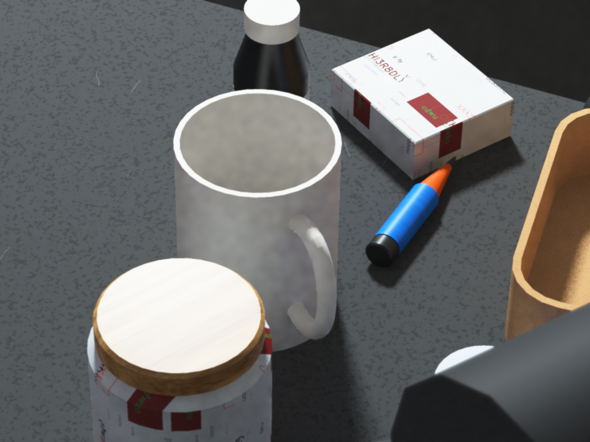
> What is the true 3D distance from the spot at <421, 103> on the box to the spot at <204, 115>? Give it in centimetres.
17.9 centimeters
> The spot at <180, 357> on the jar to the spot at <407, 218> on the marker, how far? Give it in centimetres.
26.7 centimeters
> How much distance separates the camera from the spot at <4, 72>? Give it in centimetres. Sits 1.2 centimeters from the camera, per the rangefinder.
About 132.8 centimeters, going by the photo. Is 1.2 centimeters a typo?
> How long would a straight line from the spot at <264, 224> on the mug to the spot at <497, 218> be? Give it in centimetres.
19.5 centimeters
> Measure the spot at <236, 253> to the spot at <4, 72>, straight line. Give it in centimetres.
29 centimeters
